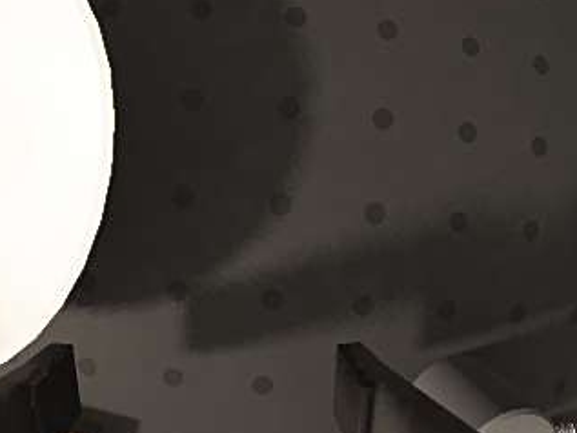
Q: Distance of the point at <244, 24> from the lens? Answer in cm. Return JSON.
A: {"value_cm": 16}
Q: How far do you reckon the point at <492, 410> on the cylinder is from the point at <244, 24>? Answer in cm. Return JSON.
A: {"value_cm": 15.3}
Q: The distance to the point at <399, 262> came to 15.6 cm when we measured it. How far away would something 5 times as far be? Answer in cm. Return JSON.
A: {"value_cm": 78}
